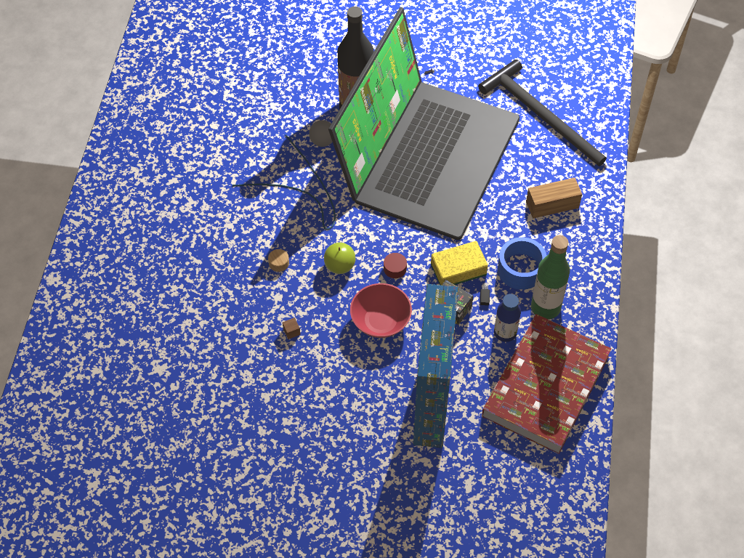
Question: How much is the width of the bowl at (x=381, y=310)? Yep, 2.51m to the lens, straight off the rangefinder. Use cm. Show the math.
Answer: Distance ~ 251.0 cm (from the question)
Opposite edges: (360, 330), (400, 290)
Size in pixels = sqrt((400 - 360)**2 + (330 - 290)**2) = 57 px
Focal length ~ 1280 px
Actual size = distance * size in pixels / focal length = 251.0 * 57 / 1280 = 11.2 cm
